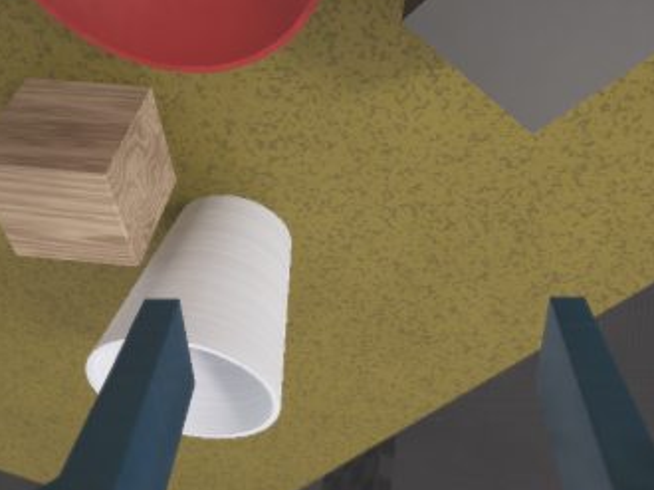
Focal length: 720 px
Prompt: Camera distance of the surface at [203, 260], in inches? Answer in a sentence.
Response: The depth is 13.2 inches.

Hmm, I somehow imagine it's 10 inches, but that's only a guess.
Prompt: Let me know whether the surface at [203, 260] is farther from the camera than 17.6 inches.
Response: No

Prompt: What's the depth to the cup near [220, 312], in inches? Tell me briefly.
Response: About 12.5 inches from the camera.

